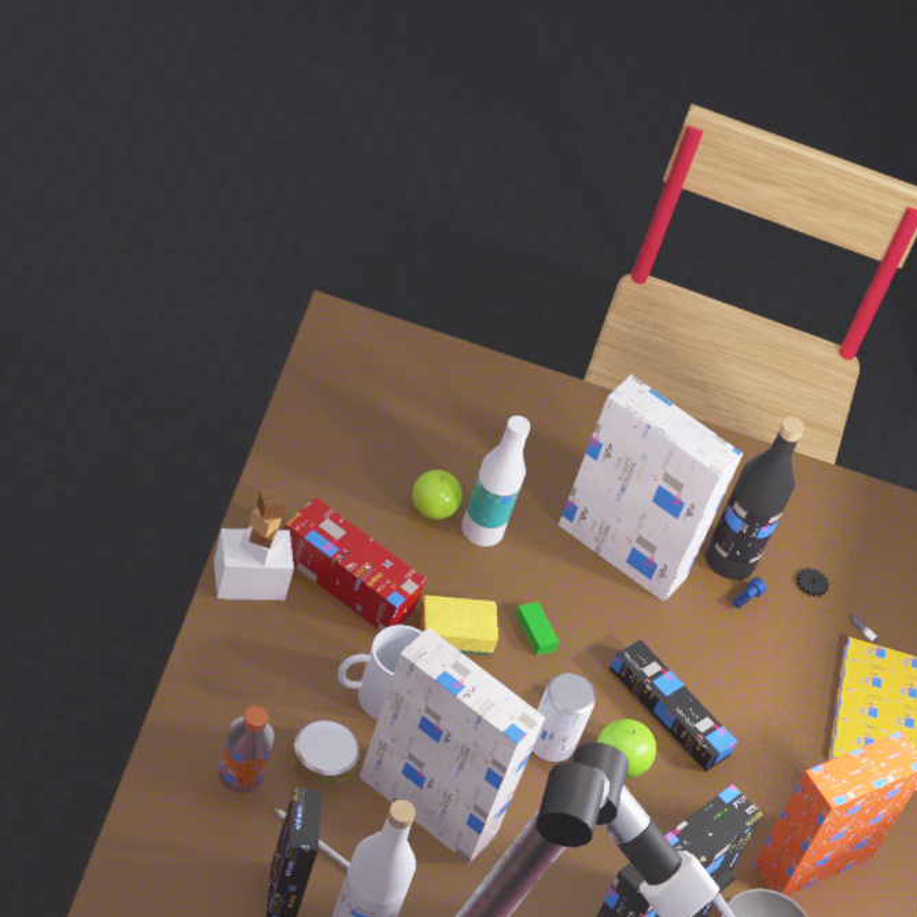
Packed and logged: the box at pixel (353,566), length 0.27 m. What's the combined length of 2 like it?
0.54 m

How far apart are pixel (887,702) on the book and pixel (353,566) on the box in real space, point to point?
Approx. 1.01 m

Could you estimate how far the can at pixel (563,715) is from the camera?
Approx. 4.88 m

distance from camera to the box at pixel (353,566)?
Approx. 5.03 m

